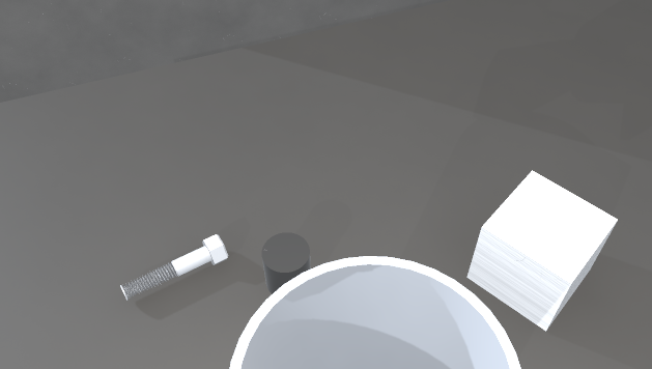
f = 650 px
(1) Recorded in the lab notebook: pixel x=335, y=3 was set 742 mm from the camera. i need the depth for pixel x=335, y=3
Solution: 742 mm
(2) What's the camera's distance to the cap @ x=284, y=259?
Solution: approximately 298 mm
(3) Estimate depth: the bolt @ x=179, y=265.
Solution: approximately 313 mm
